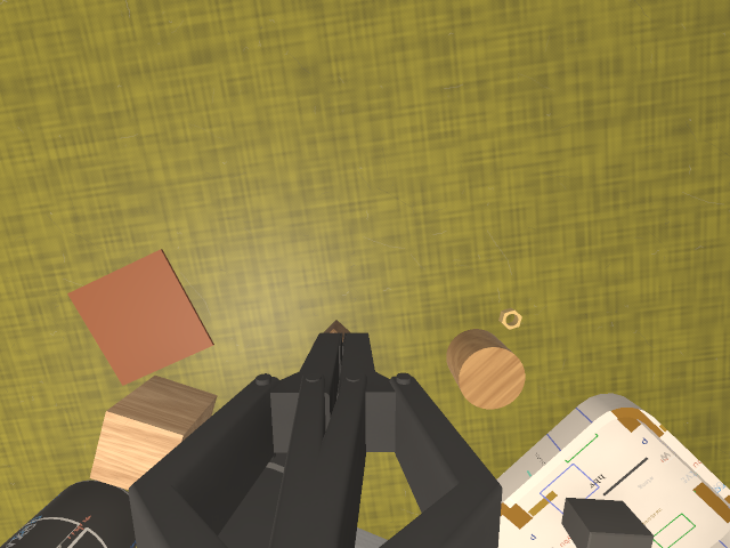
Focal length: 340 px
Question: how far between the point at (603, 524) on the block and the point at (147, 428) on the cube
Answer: 321 mm.

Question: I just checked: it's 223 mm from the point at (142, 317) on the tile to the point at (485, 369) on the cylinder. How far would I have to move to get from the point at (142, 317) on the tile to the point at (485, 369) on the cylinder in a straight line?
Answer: 223 mm.

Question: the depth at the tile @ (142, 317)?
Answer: 231 mm.

